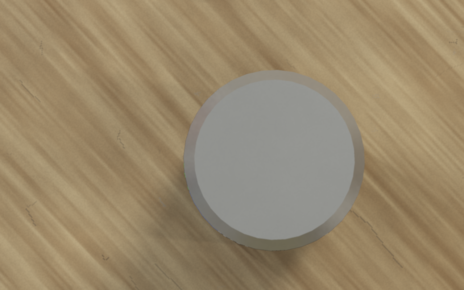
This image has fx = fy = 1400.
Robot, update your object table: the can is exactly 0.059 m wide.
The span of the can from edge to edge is 0.059 m.
